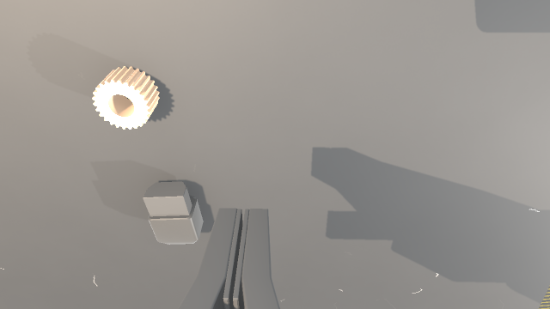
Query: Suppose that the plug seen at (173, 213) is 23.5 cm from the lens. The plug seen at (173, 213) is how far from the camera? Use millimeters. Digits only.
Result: 235
